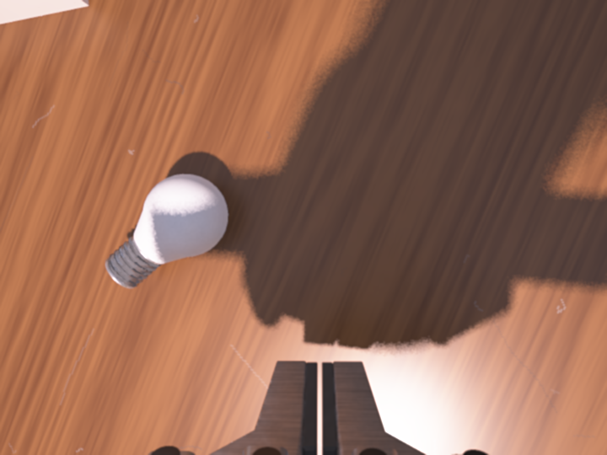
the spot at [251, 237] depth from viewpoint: 5.8 inches.
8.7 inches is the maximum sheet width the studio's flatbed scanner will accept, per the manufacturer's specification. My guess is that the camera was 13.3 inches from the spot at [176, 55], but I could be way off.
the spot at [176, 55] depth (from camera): 6 inches.
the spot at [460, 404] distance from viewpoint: 5.4 inches.
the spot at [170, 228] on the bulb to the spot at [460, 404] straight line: 3.7 inches.
